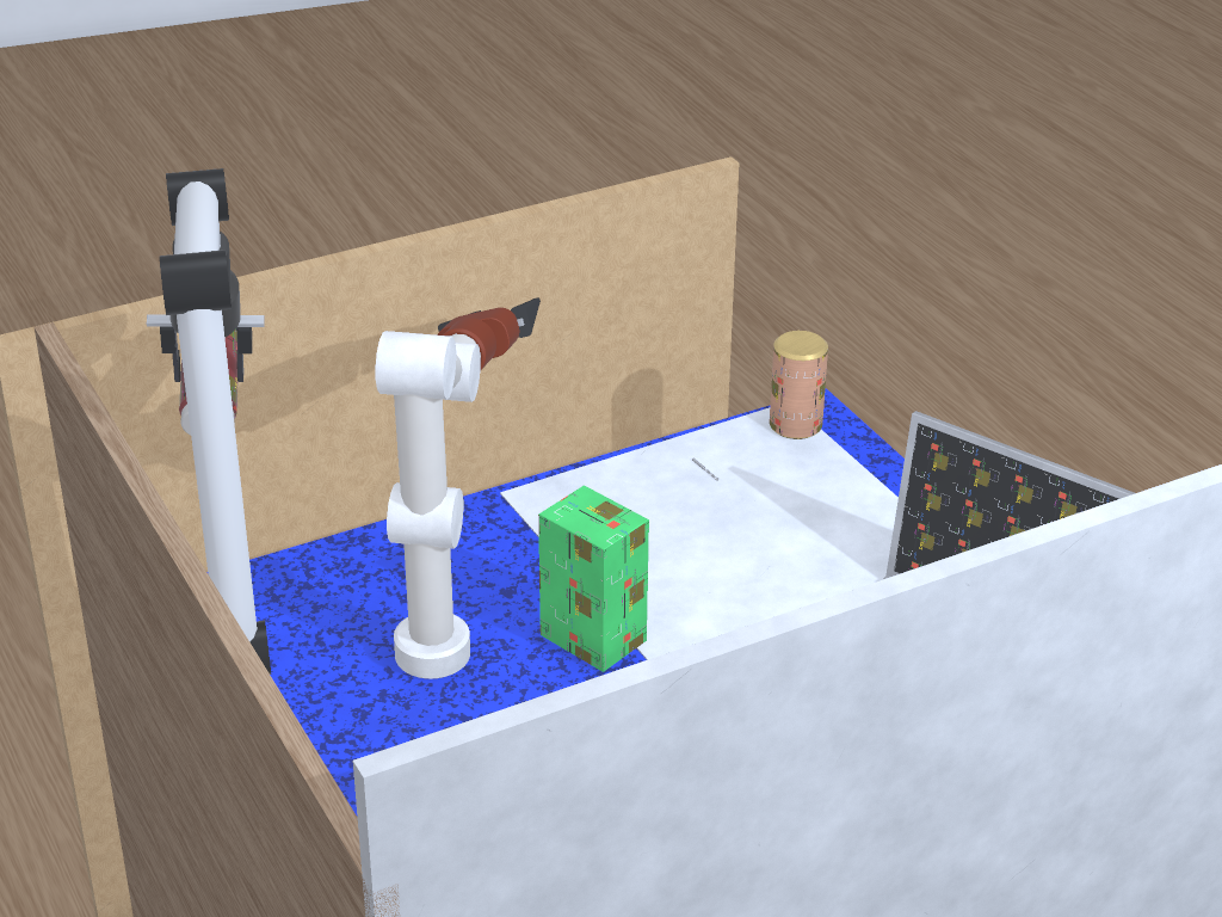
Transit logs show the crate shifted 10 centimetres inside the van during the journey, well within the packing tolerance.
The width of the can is 6 centimetres.
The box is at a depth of 228 centimetres.
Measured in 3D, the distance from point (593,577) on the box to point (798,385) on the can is 50 centimetres.
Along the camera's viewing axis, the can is 266 centimetres out.
